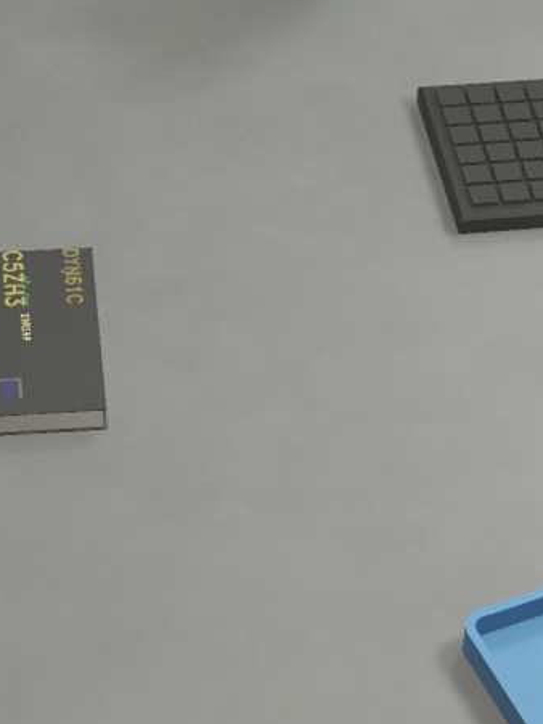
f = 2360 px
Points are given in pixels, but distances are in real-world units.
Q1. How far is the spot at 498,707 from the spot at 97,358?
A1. About 309 millimetres

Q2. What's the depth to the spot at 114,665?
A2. About 1164 millimetres

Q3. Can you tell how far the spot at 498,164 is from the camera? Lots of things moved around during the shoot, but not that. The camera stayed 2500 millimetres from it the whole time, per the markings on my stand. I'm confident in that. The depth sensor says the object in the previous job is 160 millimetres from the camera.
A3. 2500 millimetres

